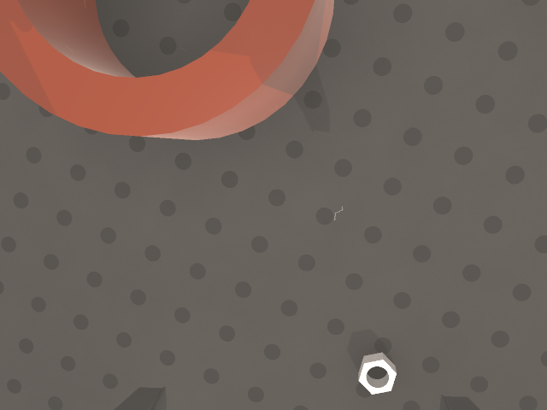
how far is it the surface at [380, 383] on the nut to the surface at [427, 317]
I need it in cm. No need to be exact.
Around 3 centimeters, point to point.
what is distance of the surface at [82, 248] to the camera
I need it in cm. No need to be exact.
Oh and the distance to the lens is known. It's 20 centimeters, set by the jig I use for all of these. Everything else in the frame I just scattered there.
20 centimeters, going by the figure you gave.
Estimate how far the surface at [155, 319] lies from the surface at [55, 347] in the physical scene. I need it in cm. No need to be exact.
It comes to 5 centimeters.
